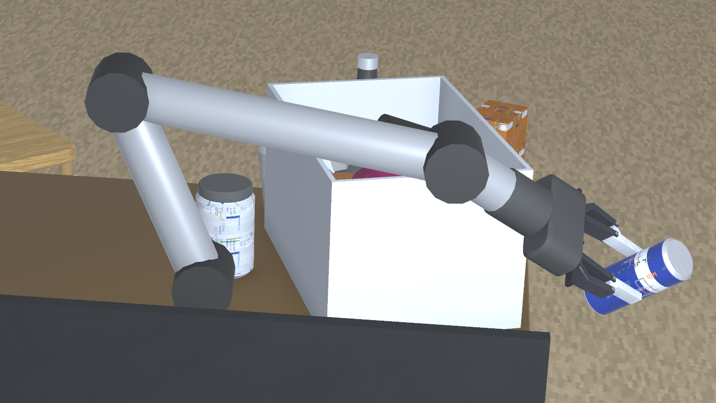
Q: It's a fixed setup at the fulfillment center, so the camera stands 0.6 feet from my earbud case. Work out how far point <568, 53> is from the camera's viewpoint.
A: Approximately 19.4 feet.
